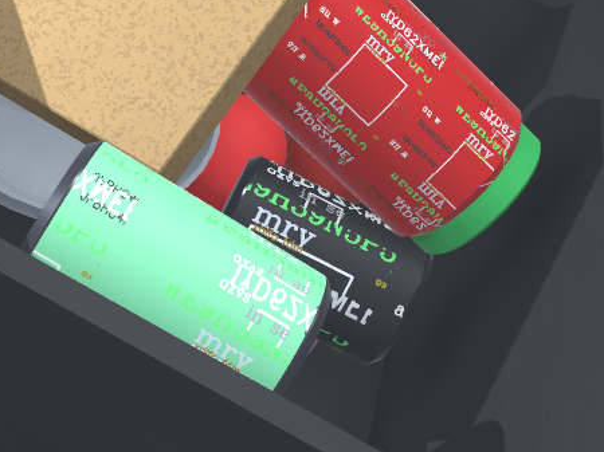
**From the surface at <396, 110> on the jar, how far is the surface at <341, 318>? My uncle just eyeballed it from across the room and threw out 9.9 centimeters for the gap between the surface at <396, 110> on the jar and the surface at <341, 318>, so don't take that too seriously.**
11.8 centimeters.

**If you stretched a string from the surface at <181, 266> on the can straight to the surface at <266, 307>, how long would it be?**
3.5 centimeters.

